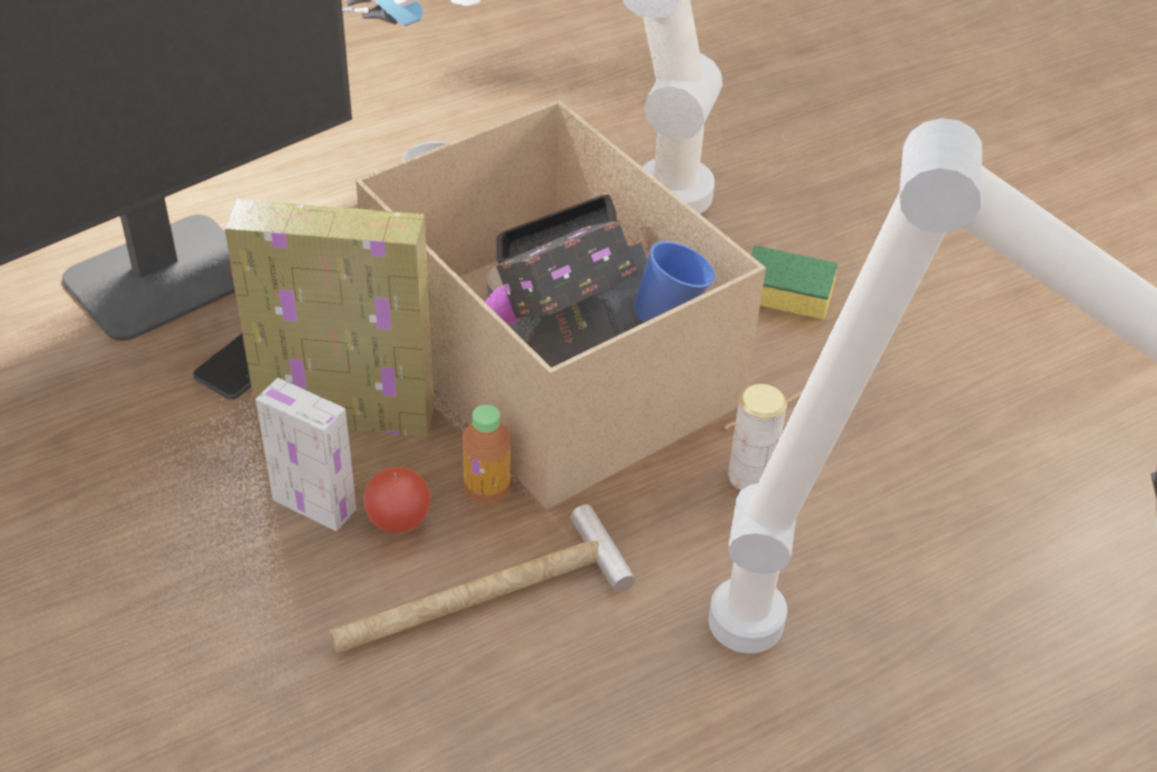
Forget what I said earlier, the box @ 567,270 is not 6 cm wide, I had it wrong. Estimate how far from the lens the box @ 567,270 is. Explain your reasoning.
Physical span ≈ 7.3 cm
Endpoints: (554, 240), (580, 300)
Span in pixels = √((580 − 554)² + (300 − 240)²) = 65 px
Focal length ≈ 1510 px
Distance from the camera = focal length × physical span ÷ span in pixels = 1510 × 7.3 ÷ 65 = 169.6 cm
